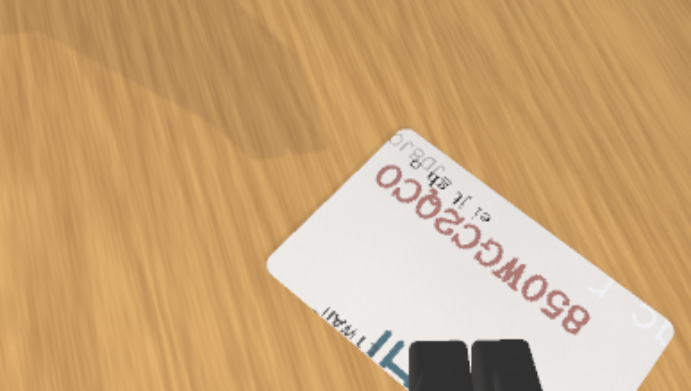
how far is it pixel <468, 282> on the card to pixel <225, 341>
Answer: ~2.3 inches
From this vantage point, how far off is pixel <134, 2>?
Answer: ~10.2 inches
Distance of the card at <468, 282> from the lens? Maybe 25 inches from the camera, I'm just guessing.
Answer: ~8.7 inches
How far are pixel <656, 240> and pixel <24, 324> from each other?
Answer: ~6 inches
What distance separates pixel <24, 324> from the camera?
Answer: ~8.5 inches
